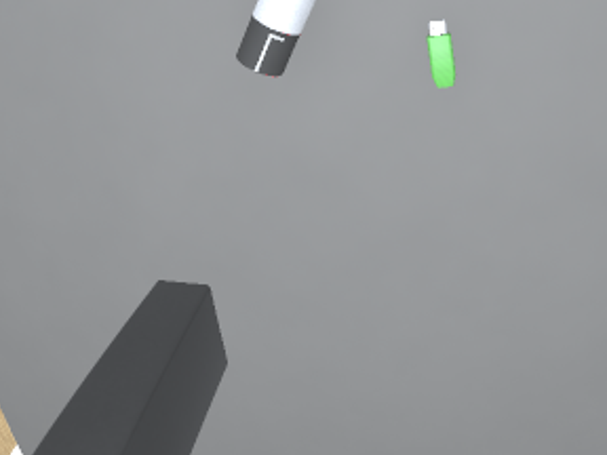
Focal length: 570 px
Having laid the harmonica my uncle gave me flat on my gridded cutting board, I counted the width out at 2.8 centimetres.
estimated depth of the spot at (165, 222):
36 centimetres.
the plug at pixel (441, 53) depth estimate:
26.6 centimetres.
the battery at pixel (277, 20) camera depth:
25.7 centimetres.
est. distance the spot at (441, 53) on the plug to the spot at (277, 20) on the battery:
8.2 centimetres.
